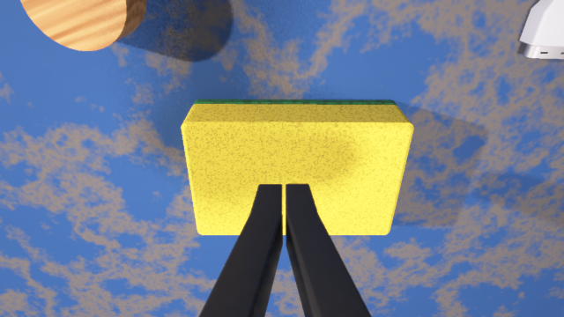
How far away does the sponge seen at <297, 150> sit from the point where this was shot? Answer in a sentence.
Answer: The sponge seen at <297, 150> sits about 16.9 centimetres away.
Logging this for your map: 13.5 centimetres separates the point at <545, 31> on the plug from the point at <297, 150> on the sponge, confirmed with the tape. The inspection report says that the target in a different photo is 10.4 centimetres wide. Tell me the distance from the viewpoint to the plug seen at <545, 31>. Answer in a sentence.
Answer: That's 16.8 centimetres.
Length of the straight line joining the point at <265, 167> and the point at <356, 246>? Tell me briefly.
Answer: 11.9 centimetres
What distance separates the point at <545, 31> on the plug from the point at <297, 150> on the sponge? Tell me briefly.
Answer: According to the information above, 13.5 centimetres.
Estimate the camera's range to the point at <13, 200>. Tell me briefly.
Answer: 23.4 centimetres from the camera.
